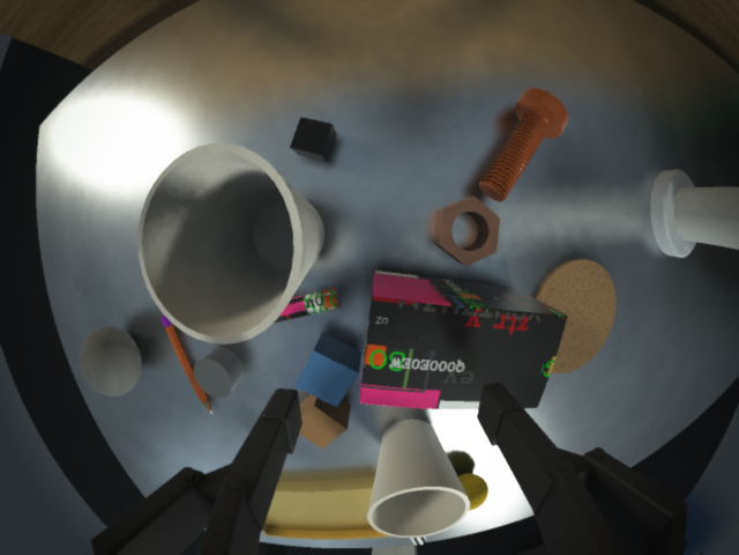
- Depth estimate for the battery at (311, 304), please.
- It's roughly 7.4 inches from the lens.
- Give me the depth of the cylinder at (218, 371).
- About 7.5 inches from the camera.
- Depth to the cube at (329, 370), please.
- That's 7 inches.
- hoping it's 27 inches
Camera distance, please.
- 7 inches, roughly.
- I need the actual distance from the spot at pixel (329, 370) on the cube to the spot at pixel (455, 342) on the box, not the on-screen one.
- They're about 3.4 inches apart.
